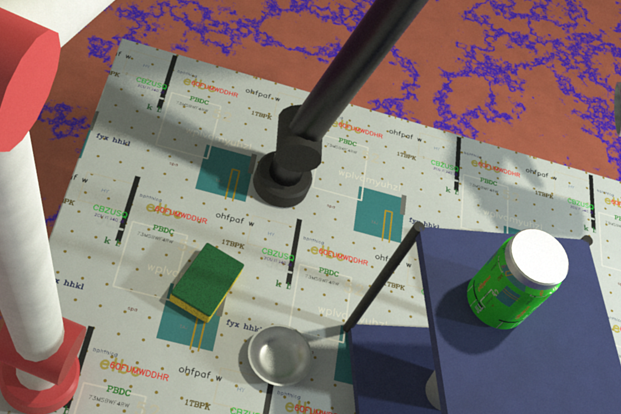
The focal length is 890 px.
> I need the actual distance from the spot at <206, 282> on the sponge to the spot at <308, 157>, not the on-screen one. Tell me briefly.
Around 226 millimetres.
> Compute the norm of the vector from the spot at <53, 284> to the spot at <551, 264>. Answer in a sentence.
The distance is about 498 millimetres.
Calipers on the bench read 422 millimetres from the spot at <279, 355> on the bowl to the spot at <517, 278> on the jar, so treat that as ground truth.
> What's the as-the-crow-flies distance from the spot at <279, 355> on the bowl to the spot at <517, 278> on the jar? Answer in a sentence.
That's given as 422 millimetres.
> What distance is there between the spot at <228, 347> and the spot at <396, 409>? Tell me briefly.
Straight line: 244 millimetres.
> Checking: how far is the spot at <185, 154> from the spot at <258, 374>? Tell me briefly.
374 millimetres
